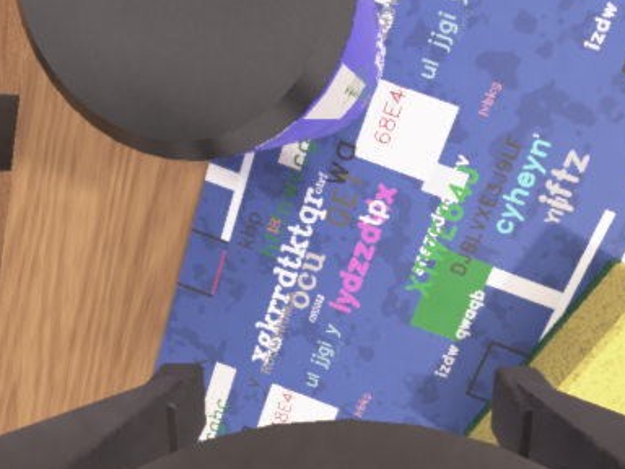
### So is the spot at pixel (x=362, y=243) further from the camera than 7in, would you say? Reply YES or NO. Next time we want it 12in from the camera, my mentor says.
YES

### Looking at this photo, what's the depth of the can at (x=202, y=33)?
3.5in

